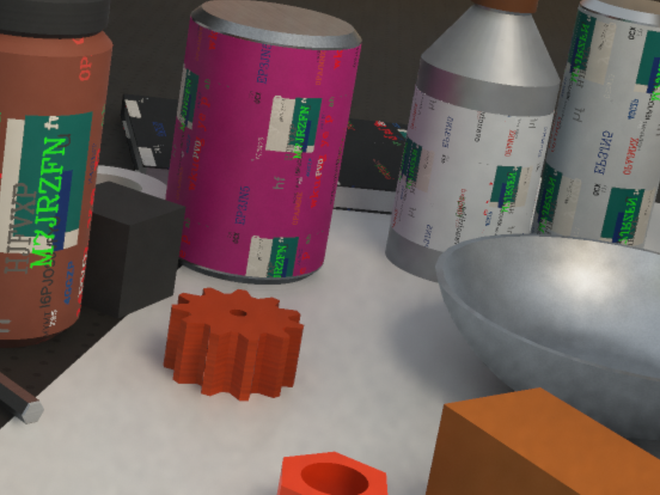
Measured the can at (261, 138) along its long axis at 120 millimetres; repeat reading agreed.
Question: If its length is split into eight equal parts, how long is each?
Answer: 15 millimetres.

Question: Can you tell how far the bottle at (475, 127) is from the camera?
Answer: 654 millimetres.

